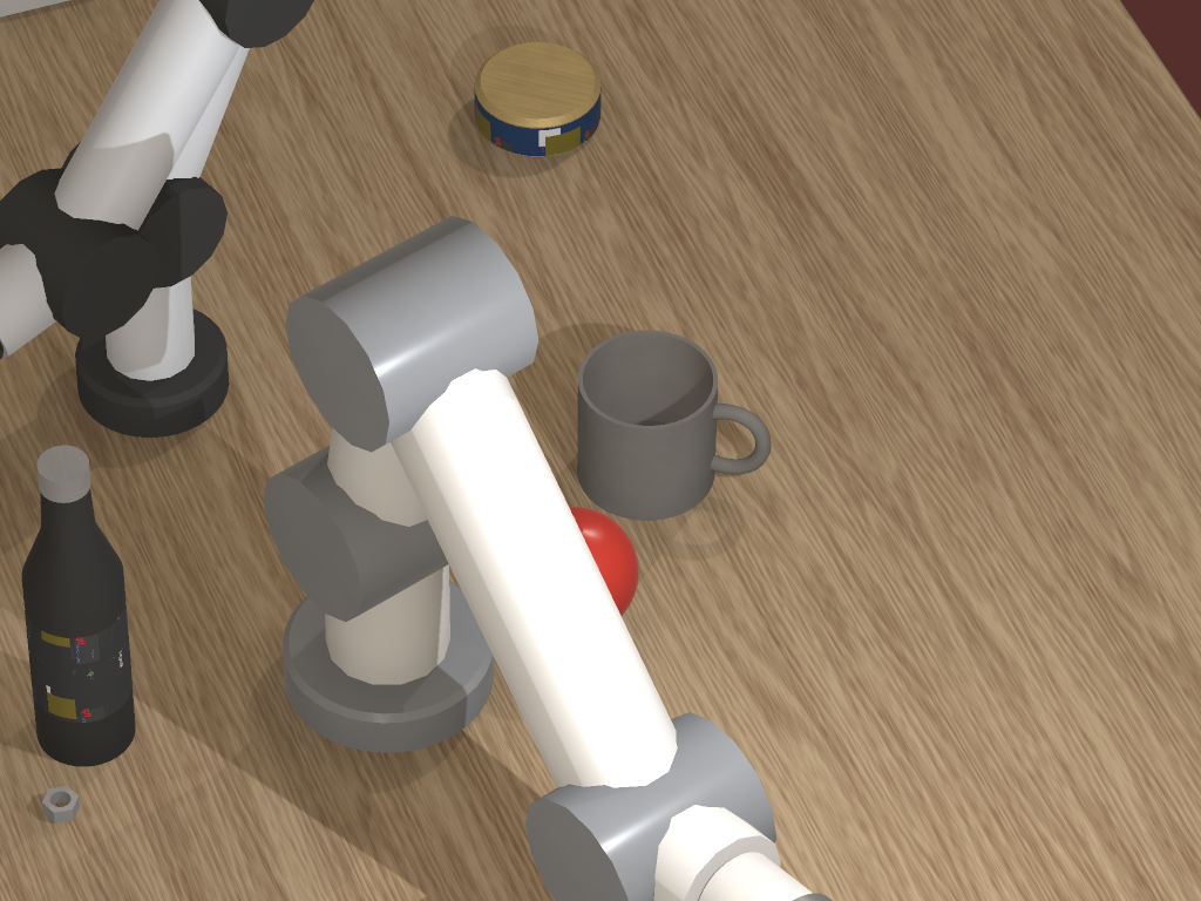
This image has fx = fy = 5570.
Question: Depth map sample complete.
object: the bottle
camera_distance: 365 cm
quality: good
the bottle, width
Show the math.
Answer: Depth: about 365.0 cm (as stated)
Edges: (24, 610), (126, 601)
Size in the image = sqrt((126 - 24)^2 + (610 - 601)^2) = 102 px
Actual size = depth * size in the image / focal length = 365.0 * 102 / 5570 = 6.7 cm
